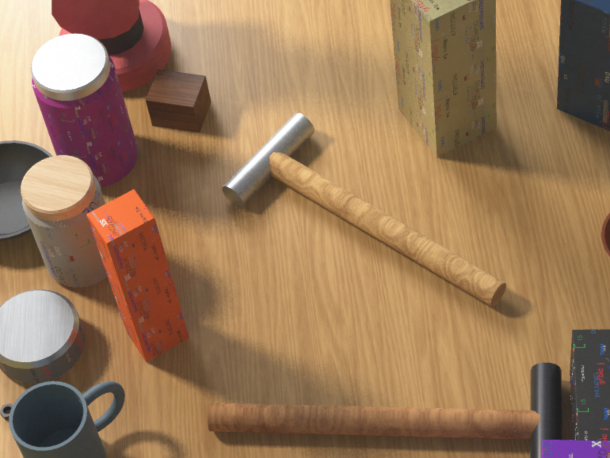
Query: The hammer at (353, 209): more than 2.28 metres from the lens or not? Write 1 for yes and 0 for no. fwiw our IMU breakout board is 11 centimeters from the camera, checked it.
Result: 0.
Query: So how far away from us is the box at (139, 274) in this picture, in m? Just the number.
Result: 1.43
